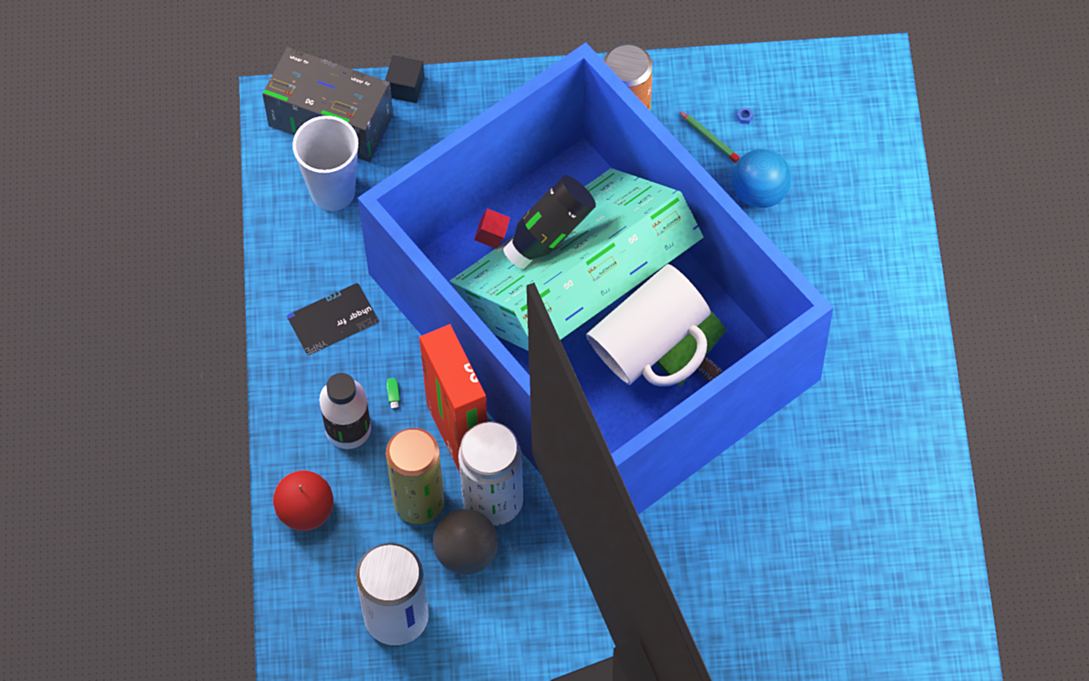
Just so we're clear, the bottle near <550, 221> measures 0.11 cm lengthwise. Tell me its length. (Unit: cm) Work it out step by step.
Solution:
0.11 cm can't be right, so I'll go by the picture.
Distance ≈ 298.6 cm
Endpoints: (511, 260), (583, 186)
Span in pixels = √((583 - 511)² + (260 - 186)²) = 103 px
Focal length ≈ 2900 px
Real span = distance · span in pixels / focal length = 298.6 · 103 / 2900 = 10.6 cm
